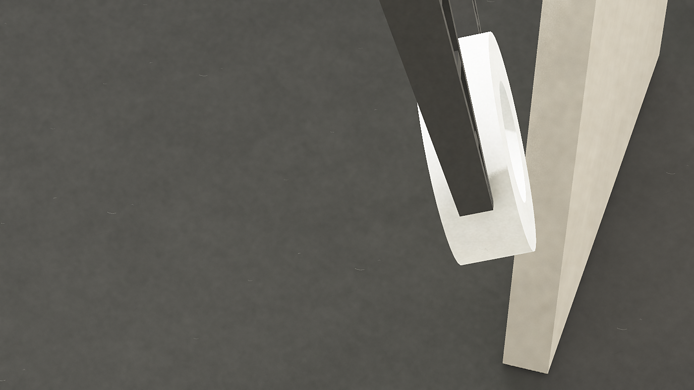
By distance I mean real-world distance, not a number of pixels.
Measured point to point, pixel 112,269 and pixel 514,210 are 161.4 cm apart.
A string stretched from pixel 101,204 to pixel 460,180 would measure 170.9 cm.
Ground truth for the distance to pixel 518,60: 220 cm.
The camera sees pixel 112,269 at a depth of 189.8 cm.
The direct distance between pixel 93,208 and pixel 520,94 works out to 47.8 cm.
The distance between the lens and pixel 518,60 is 220 cm.
